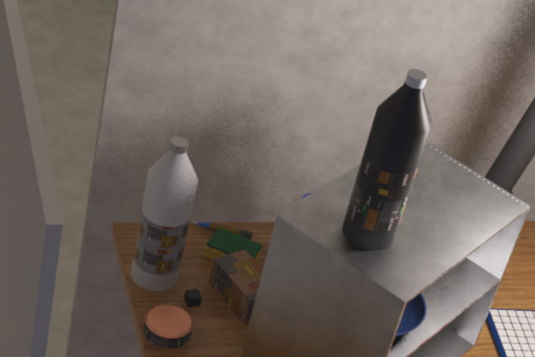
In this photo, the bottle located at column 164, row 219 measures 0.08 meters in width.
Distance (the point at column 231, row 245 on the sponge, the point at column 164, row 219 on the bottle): 0.22 meters
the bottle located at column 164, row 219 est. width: 0.08 meters
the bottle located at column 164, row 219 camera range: 2.21 meters
